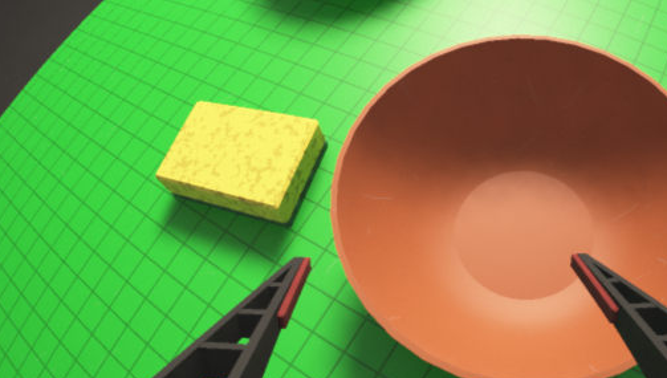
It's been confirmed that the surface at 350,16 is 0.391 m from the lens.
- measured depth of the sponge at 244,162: 0.31 m
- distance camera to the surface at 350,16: 0.391 m
